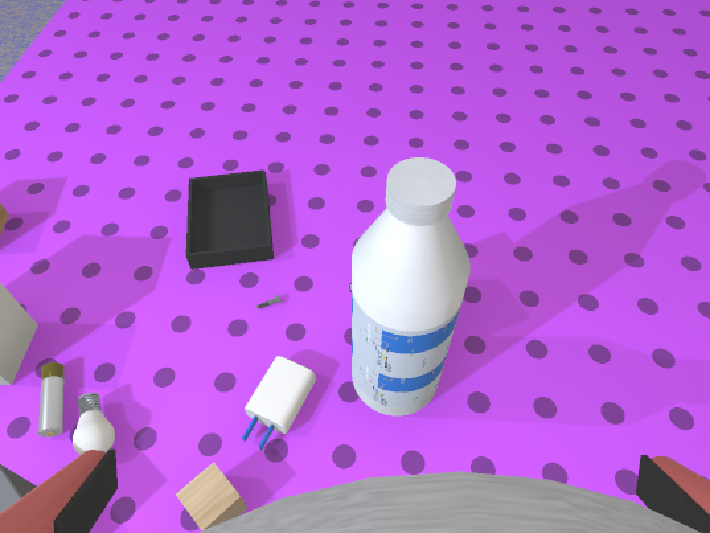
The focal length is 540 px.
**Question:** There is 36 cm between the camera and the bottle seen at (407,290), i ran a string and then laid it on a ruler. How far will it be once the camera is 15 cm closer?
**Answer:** 21 cm

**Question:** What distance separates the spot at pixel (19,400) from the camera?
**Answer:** 52.2 cm

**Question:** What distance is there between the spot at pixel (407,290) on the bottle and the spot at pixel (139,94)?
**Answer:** 64.9 cm

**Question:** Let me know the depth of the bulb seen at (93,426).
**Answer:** 47.2 cm

